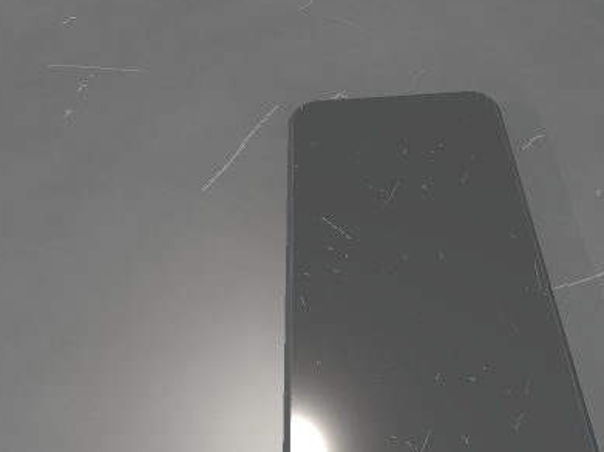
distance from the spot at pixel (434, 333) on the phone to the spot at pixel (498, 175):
6 centimetres
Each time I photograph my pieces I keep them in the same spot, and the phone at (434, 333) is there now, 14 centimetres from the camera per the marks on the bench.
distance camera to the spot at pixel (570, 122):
19 centimetres
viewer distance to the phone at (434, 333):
14 centimetres
